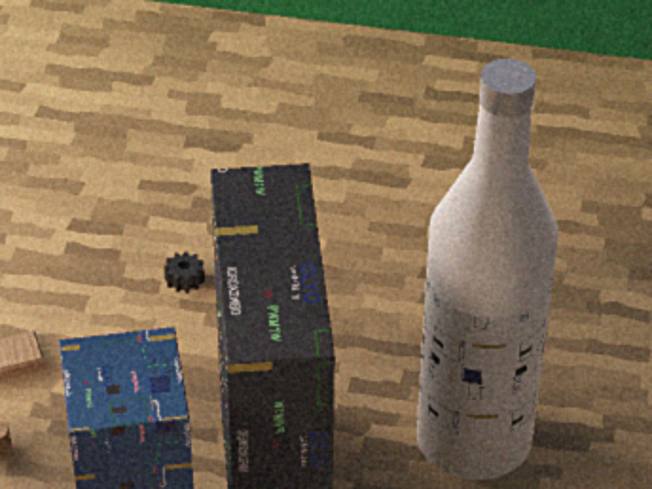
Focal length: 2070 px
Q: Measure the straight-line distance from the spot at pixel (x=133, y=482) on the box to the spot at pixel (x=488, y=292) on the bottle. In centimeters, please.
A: 24
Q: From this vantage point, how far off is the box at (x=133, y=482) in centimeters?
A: 115.3
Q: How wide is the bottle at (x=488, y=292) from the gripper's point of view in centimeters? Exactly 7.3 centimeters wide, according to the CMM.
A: 7.3
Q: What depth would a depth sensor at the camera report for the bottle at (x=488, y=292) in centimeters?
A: 122.1
